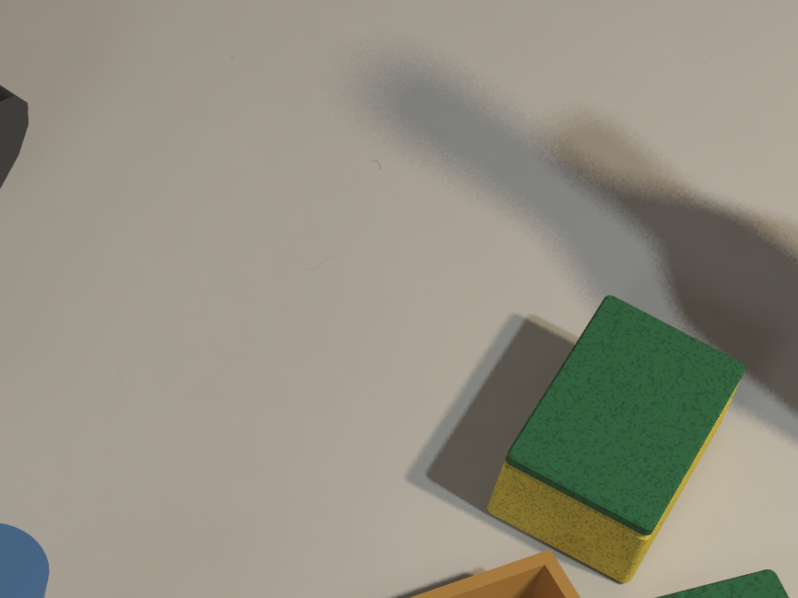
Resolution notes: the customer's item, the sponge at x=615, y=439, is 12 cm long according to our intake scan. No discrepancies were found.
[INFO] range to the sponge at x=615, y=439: 153 cm
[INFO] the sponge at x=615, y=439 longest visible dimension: 12 cm
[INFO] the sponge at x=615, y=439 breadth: 8 cm
